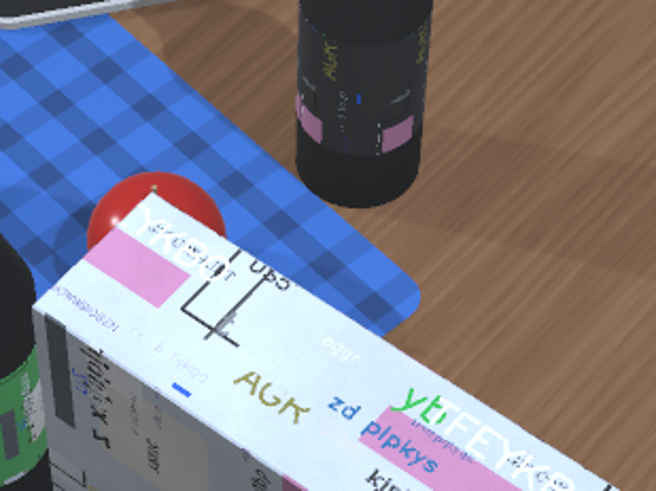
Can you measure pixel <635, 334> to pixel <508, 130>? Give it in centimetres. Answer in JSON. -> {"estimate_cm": 13.2}
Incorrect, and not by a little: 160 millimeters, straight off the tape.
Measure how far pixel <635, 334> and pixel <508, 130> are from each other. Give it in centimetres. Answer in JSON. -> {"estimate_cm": 16}
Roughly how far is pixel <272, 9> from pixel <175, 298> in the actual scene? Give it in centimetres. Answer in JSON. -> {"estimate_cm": 62.9}
